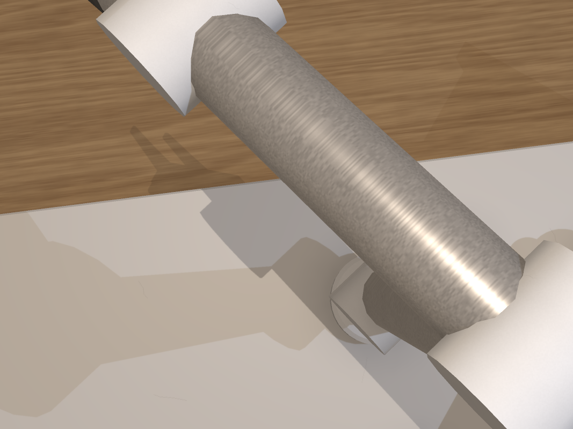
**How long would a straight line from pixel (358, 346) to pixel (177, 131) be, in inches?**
34.6 inches.

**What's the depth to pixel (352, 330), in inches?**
31.3 inches.

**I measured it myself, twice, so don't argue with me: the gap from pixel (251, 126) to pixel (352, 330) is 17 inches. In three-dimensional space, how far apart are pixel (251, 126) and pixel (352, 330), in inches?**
17 inches.

